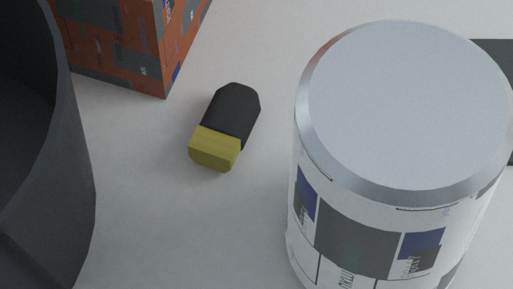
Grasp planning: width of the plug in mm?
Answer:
22 mm
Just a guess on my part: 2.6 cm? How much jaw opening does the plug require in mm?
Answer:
22 mm
